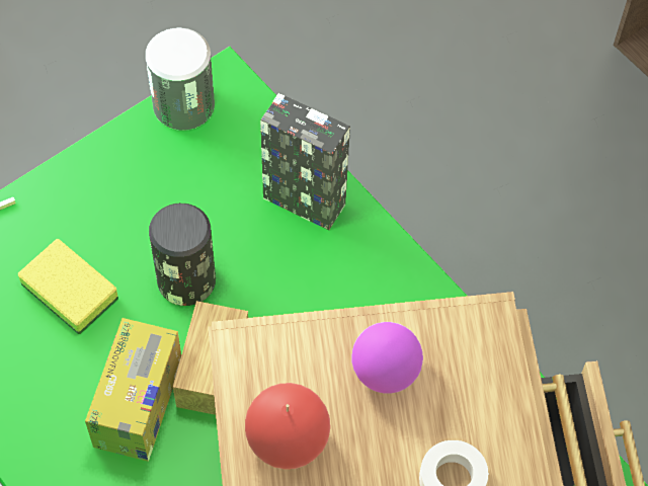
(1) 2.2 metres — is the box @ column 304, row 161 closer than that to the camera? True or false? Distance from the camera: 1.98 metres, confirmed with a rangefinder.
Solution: True
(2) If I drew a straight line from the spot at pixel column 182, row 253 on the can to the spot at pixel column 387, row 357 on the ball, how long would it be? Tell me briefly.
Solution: I get 0.45 metres.
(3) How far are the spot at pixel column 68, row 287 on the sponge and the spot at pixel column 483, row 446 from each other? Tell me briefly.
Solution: It comes to 0.69 metres.
